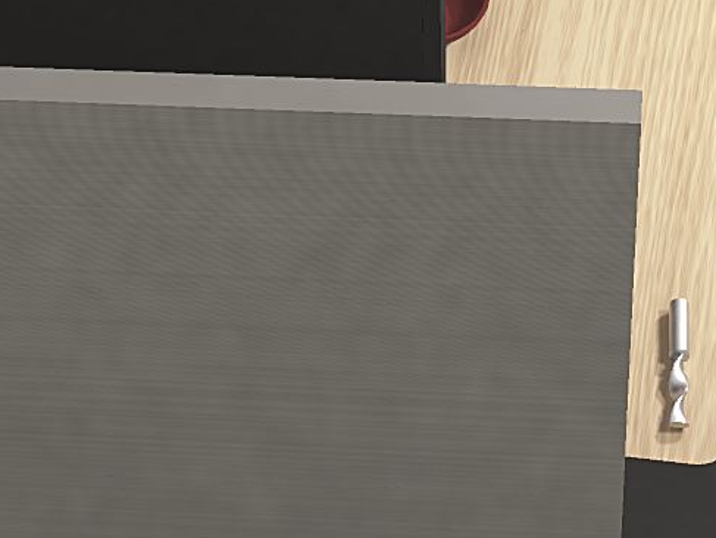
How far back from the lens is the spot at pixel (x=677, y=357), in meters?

I'd say 2.02 m.

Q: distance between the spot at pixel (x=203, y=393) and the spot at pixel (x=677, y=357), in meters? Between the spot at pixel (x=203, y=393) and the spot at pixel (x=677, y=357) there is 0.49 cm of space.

Roughly 0.49 m. The 0.49 cm figure must have the wrong number or unit.

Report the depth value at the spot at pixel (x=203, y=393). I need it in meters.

It's about 1.61 m away.

